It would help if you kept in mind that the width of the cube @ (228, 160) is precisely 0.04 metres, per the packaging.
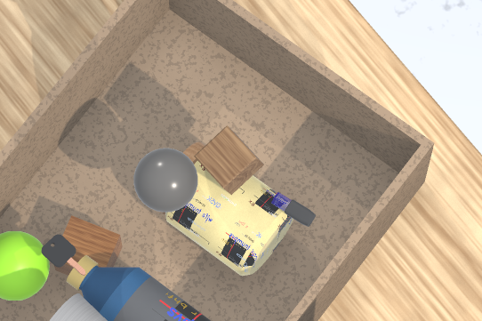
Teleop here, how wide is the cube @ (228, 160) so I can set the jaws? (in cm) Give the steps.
Physical span = 4.0 cm (given)
So the width is 4.0 cm.
